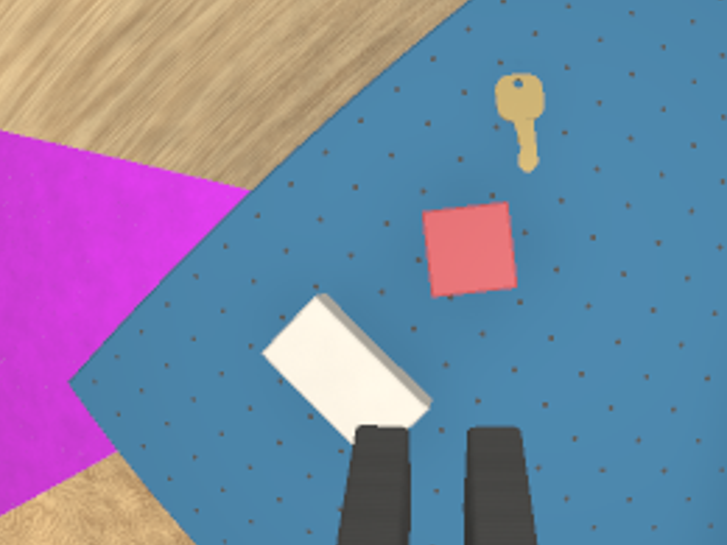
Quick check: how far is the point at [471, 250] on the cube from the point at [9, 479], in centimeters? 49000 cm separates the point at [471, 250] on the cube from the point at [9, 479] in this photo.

I think there's been a mix-up: it looks like 159.2 cm, not 49000 cm.

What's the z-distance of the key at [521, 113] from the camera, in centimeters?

Approximately 22.3 cm.

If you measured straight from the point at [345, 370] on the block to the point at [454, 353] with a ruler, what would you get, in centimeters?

Approximately 4.4 cm.

